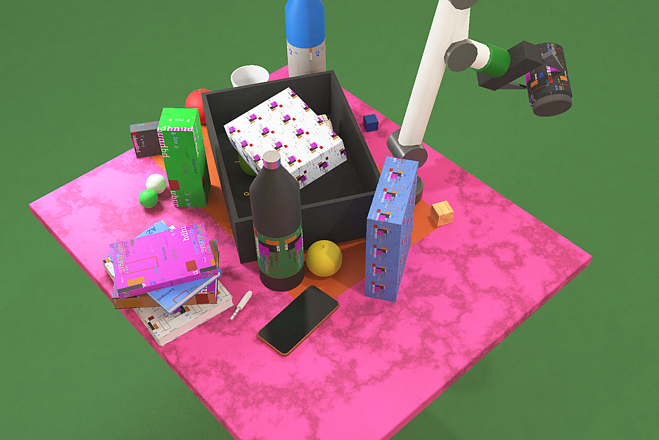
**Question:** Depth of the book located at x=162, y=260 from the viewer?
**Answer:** 4.9 ft

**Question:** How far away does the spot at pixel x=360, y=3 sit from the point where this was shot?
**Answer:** 12.1 ft

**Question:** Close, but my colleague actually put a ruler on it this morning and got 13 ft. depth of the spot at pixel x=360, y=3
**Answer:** 13 ft

